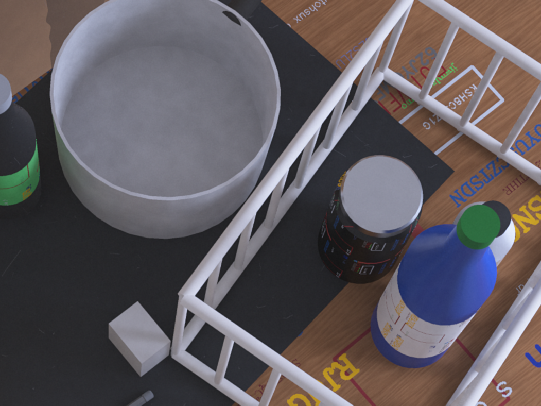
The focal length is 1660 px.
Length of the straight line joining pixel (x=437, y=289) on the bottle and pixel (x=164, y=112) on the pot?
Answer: 1.2 ft
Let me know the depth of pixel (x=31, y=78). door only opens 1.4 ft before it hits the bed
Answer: 7.4 ft
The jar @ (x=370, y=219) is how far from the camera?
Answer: 4.6 ft
